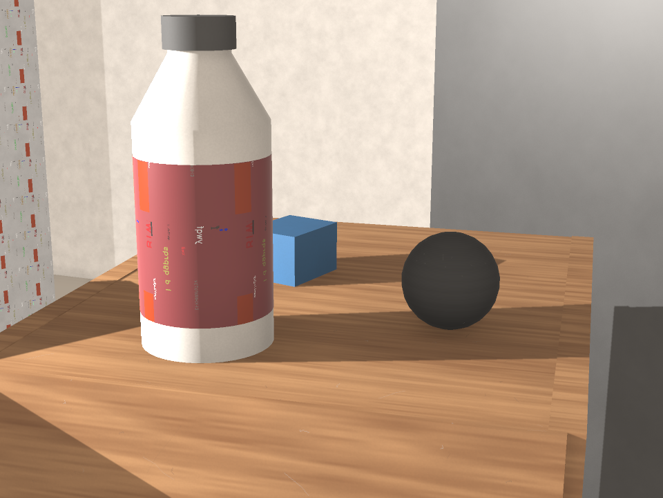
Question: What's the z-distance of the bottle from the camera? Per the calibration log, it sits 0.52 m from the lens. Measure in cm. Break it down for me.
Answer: Distance from the camera ≈ 52.0 cm (your figure)
Answer: 52.0 cm
